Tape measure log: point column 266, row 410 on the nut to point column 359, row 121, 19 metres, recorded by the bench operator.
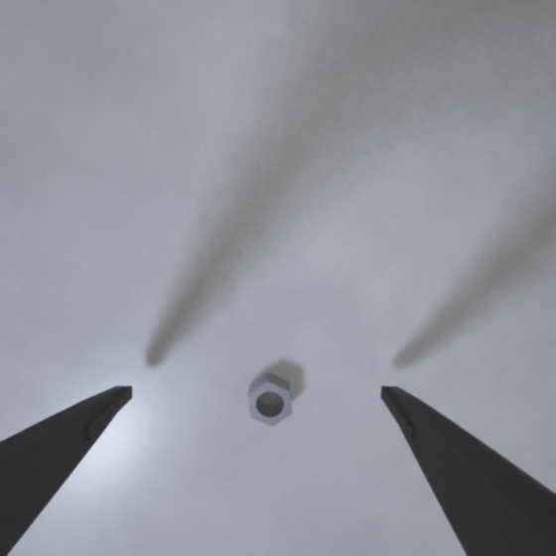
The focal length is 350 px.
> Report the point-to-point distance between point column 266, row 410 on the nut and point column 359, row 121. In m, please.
It looks closer to 0.114 metres, so I'd double-check that 19 metres.
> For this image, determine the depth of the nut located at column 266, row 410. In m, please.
0.137 metres
